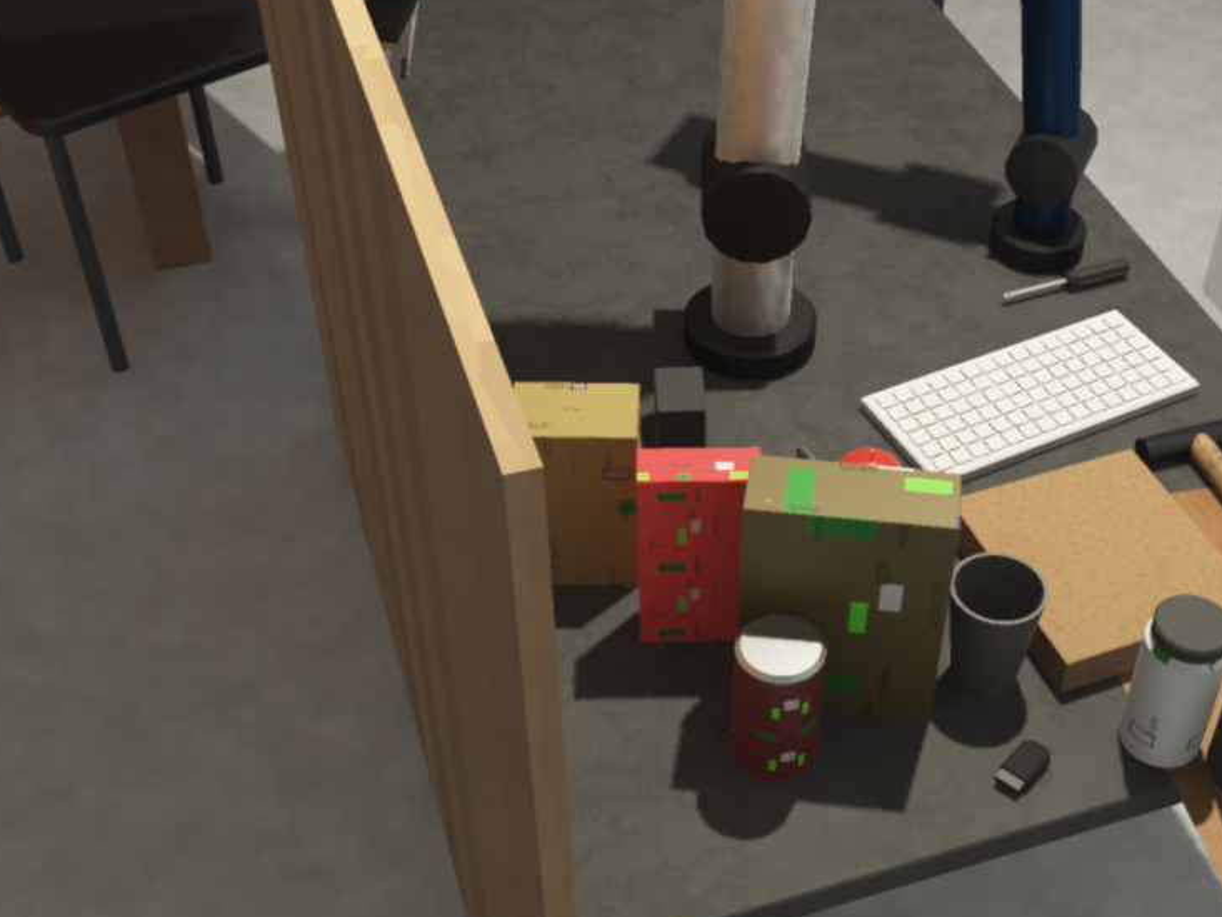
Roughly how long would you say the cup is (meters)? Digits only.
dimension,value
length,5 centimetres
0.05
